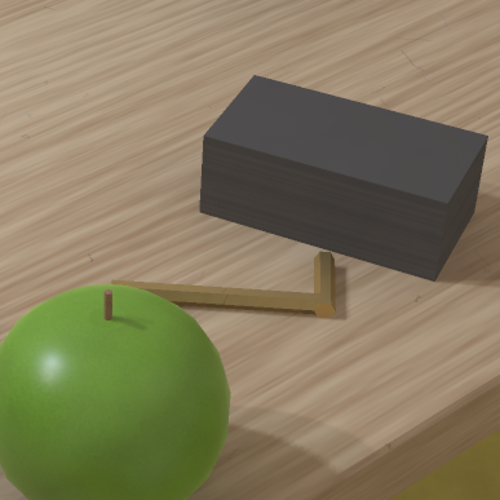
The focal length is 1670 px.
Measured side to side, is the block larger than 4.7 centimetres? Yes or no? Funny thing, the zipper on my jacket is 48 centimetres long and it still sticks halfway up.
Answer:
yes
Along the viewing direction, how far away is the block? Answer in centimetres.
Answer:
63.5
